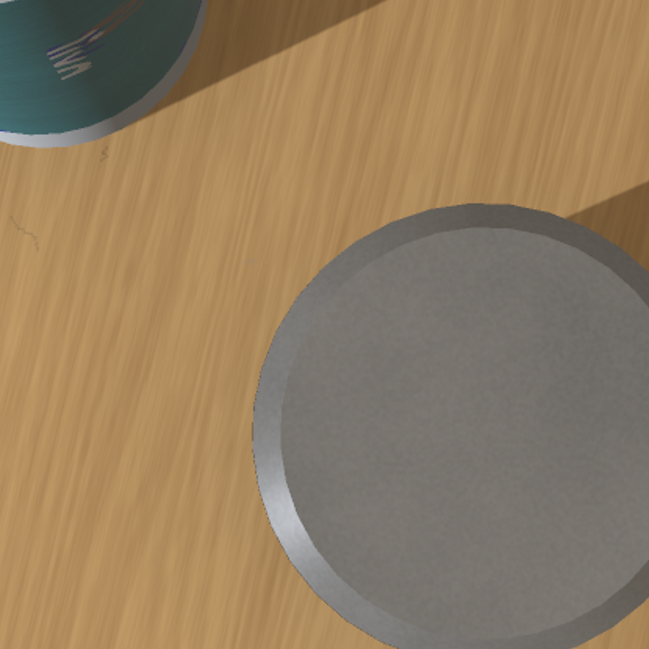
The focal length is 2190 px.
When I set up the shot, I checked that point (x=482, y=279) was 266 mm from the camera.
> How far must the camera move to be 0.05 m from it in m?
0.216 m
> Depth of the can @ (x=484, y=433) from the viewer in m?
0.264 m
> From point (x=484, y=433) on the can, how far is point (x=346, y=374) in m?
0.018 m
